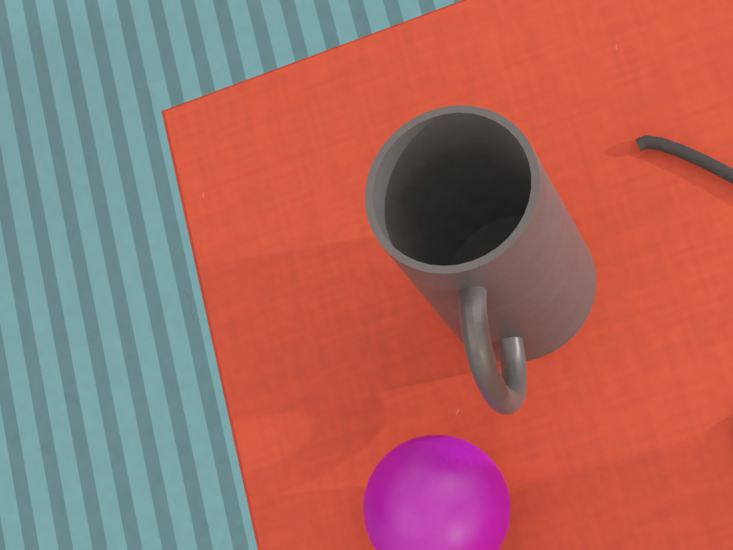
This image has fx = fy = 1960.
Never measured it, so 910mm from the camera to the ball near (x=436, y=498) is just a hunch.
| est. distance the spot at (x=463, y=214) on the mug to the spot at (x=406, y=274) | 82mm. |
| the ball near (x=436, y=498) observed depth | 729mm. |
